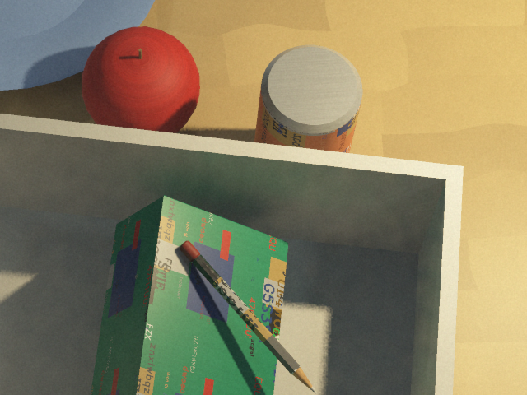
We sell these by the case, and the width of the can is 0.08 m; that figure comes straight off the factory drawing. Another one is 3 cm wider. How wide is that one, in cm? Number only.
11
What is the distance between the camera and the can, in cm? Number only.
126.1
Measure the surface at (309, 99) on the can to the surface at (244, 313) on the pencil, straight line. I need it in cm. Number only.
17.7
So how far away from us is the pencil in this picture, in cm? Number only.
121.9
